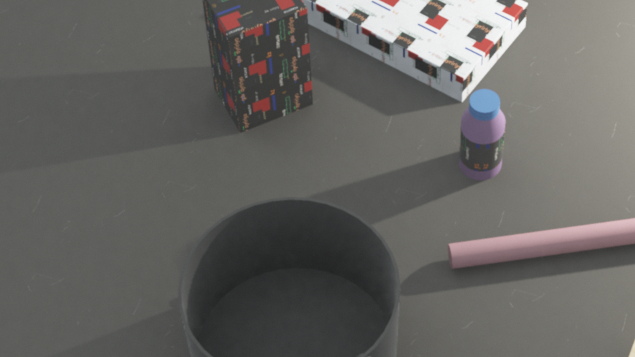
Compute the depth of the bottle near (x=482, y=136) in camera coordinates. 1.6 meters
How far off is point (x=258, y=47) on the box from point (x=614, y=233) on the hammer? 0.4 meters
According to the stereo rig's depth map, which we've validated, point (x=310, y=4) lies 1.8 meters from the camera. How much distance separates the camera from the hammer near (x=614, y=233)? 1.6 meters
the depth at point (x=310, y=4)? 1.8 meters
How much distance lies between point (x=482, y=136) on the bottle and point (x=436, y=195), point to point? 0.1 meters
